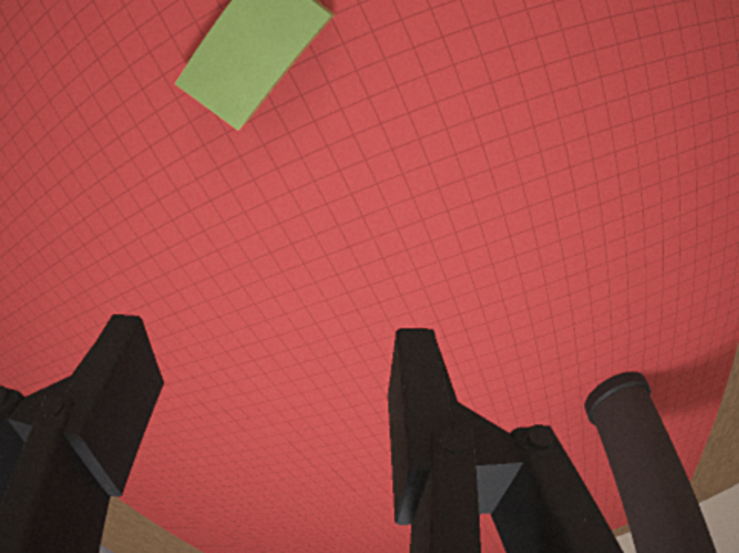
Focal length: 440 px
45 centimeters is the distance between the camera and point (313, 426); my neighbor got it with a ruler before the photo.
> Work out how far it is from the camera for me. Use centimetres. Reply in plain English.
Relative to the camera, point (313, 426) sits at a depth of 45 centimeters.
